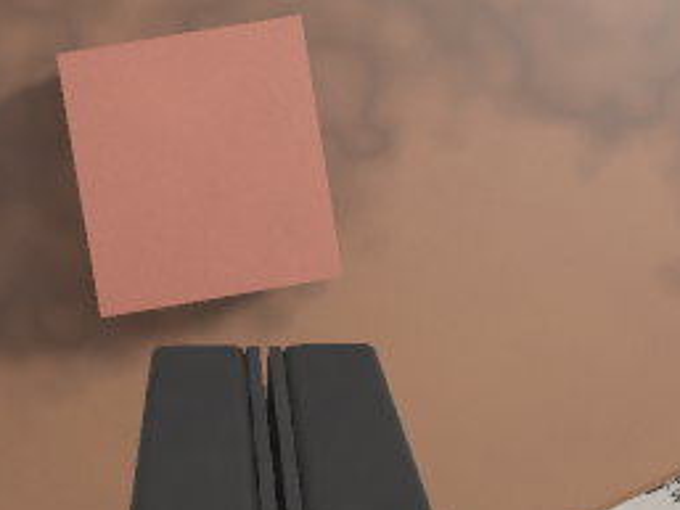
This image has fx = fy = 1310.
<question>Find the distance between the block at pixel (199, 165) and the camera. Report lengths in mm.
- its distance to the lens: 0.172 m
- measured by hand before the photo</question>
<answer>172 mm</answer>
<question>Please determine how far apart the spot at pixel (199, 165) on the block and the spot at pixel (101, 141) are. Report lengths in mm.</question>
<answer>13 mm</answer>
